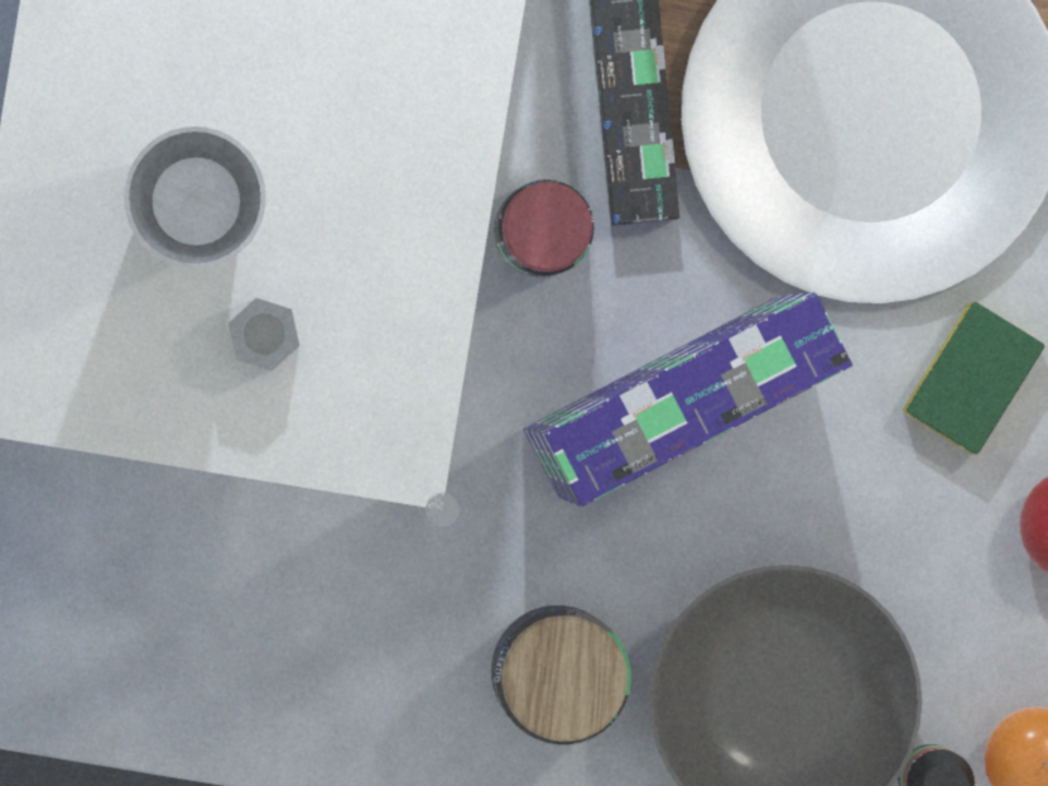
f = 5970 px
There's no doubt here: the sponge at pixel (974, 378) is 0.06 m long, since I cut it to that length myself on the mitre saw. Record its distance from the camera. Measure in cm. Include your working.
Actual size ~ 6.0 cm (from the question)
Opposite edges: (938, 434), (1008, 321)
Size in pixels = sqrt((1008 - 938)**2 + (434 - 321)**2) = 133 px
Distance from the camera = focal length * actual size / size in pixels = 5970 * 6.0 / 133 = 269.3 cm
